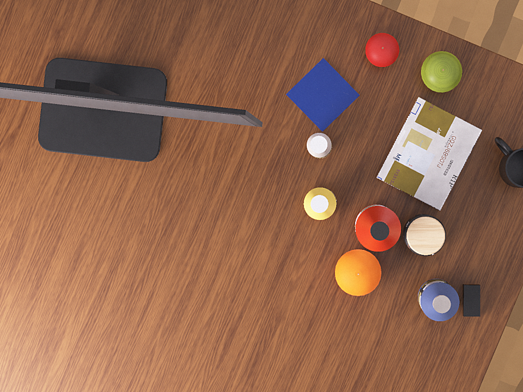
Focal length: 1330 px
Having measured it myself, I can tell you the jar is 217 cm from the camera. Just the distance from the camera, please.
It's 217 cm away.
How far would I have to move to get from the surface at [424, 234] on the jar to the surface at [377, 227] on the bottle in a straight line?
20 cm
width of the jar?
7 cm
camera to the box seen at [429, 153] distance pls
Depth: 225 cm.
